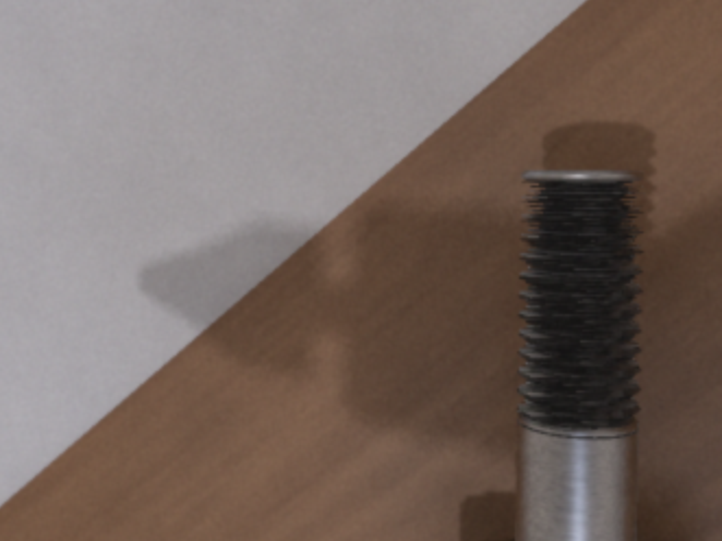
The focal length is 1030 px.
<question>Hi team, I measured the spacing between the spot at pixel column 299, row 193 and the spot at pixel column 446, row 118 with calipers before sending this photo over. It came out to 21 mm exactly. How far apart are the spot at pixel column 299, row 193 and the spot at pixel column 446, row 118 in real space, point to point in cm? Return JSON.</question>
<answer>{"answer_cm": 2.1}</answer>
